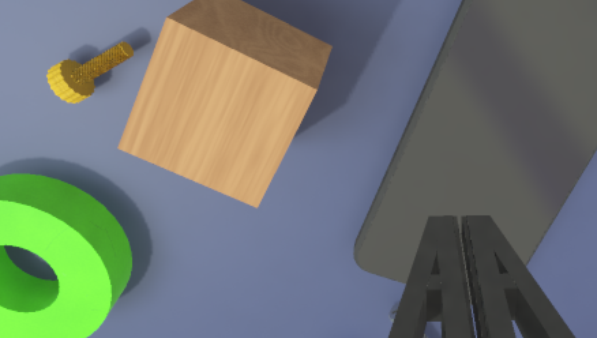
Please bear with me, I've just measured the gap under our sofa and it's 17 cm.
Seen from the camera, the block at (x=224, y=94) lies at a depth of 16.3 cm.
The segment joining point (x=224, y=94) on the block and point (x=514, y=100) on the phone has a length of 9.8 cm.
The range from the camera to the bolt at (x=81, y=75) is 20.5 cm.
